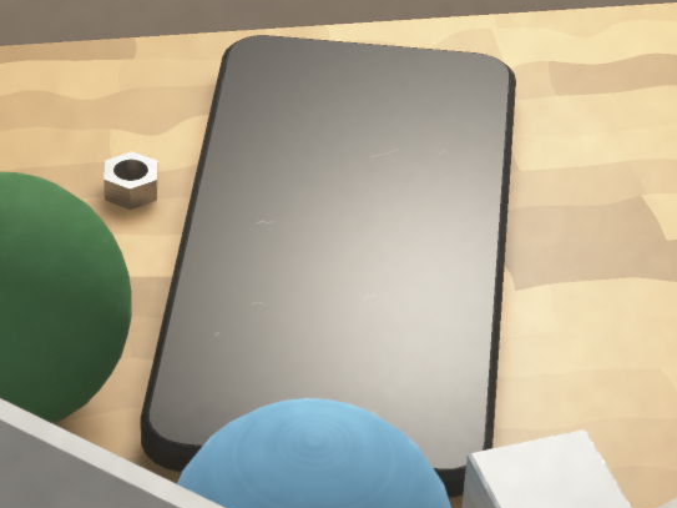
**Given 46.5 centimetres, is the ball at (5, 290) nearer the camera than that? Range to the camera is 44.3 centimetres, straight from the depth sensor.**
yes

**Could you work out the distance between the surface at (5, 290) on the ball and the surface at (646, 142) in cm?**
approx. 17.8 centimetres

